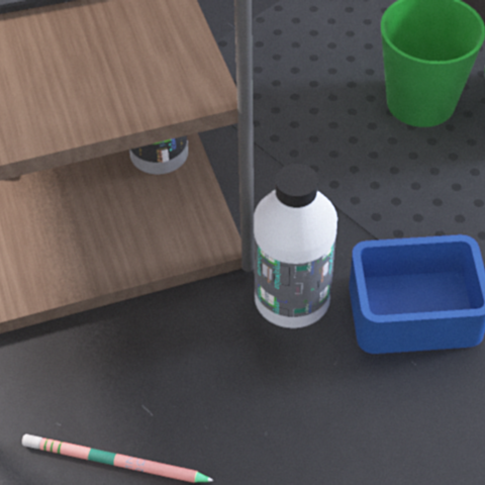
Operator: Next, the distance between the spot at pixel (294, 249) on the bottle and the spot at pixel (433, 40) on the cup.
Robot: 0.313 meters.
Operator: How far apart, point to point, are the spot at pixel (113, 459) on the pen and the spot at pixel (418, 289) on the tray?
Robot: 0.276 meters.
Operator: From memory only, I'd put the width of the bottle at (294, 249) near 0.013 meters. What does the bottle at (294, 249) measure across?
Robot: 0.059 meters.
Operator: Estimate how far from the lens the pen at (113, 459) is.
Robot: 0.777 meters.
